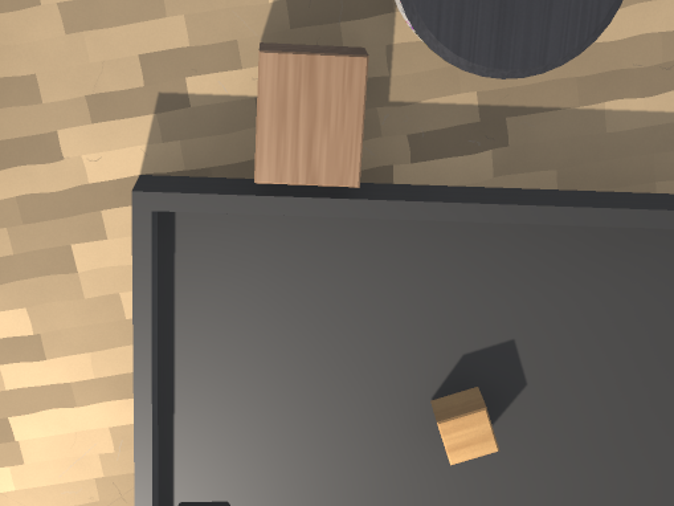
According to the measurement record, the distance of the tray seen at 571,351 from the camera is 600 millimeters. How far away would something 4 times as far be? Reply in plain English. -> That comes to 2400 millimeters.
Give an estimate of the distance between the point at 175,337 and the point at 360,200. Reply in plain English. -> I get 132 millimeters.
